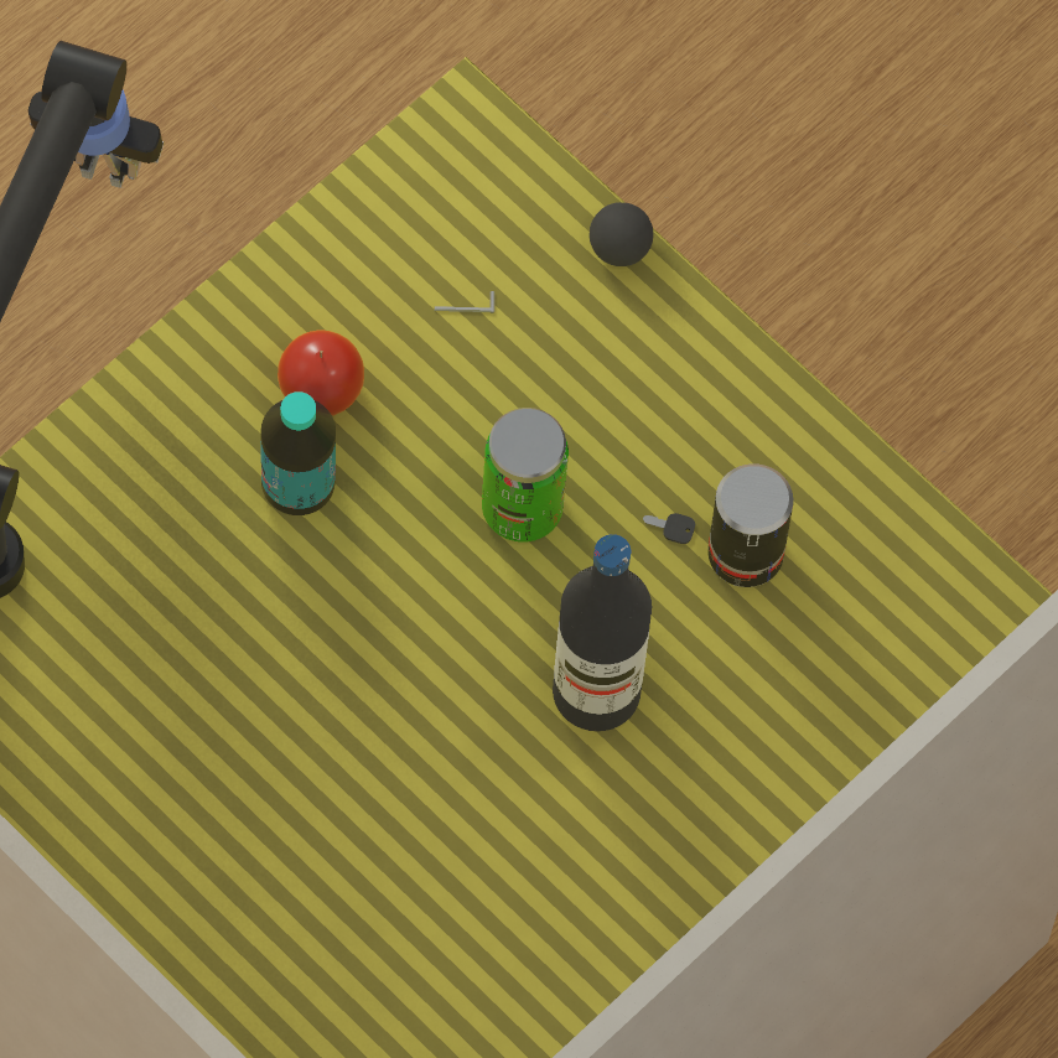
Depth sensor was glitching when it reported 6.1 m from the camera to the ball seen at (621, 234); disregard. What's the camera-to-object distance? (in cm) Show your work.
Actual size: about 5.5 cm
Edges: (590, 234), (653, 234)
Size in the image = 653 - 590 = 63 px
Focal length: about 6440 px
Distance = focal length * actual size / size in the image = 6440 * 5.5 / 63 = 562.2 cm
